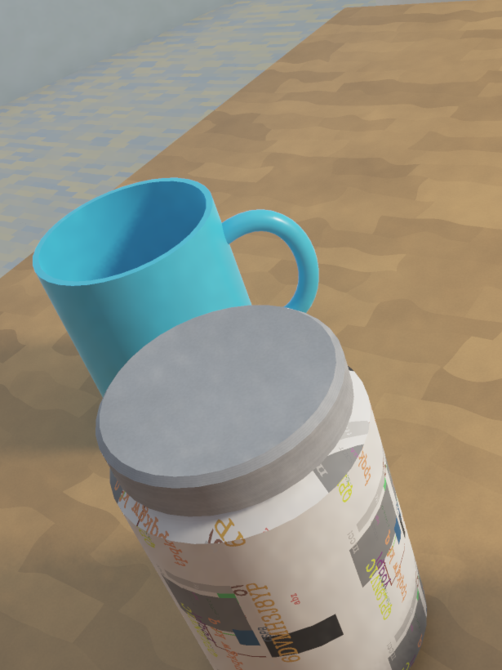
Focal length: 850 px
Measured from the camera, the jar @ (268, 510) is 22cm away.
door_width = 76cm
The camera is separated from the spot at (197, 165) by 64cm.
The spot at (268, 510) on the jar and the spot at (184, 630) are 13cm apart.
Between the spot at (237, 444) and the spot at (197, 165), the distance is 46cm.
